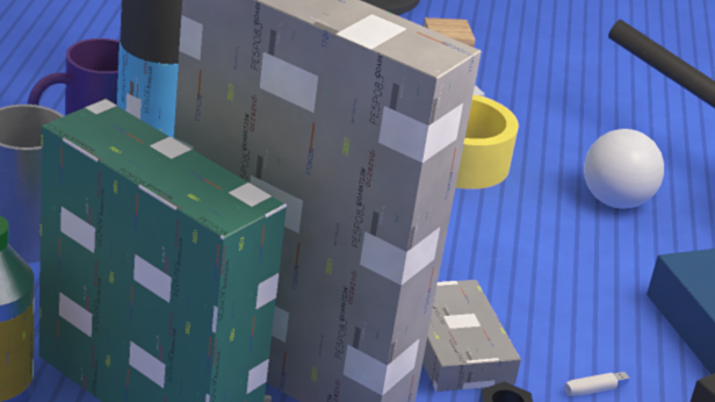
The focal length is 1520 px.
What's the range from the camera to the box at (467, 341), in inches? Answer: About 46.5in
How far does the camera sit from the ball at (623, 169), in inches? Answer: About 54.1in
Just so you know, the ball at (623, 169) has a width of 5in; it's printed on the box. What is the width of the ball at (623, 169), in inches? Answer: 5in
